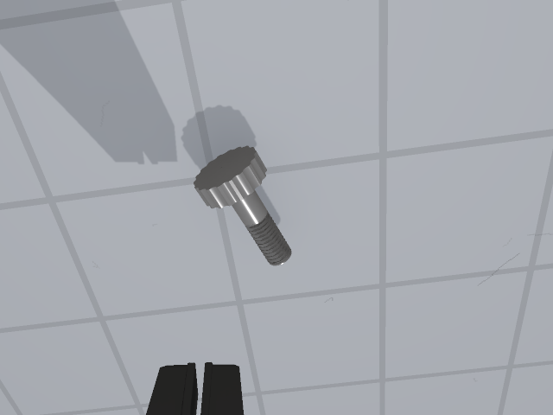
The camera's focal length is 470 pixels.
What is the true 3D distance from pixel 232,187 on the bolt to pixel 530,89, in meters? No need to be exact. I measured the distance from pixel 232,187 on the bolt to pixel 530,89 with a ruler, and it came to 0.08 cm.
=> About 0.08 m, going by the photo. Is 0.08 cm a typo?
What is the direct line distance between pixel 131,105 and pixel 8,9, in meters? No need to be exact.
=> Around 0.04 m
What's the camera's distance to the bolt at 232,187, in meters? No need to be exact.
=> Around 0.12 m
